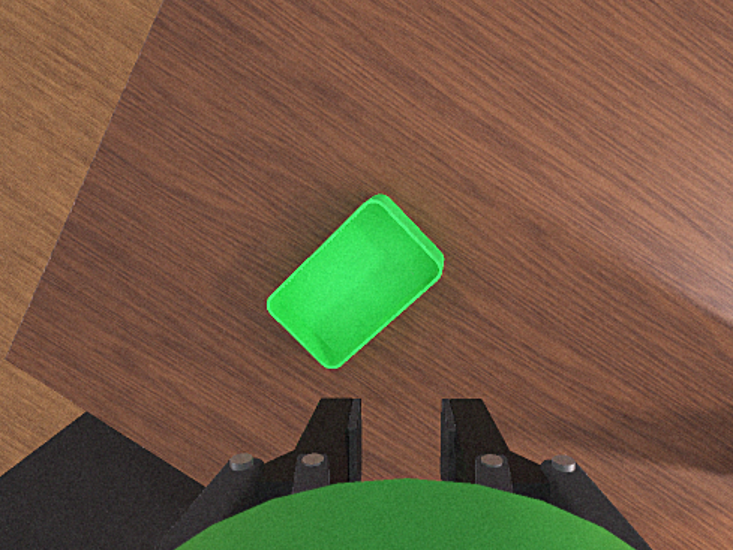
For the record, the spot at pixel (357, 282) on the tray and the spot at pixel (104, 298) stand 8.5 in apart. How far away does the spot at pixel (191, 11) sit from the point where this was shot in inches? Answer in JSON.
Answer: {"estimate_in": 15.4}
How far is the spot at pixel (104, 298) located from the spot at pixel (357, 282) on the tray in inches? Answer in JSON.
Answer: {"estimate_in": 8.5}
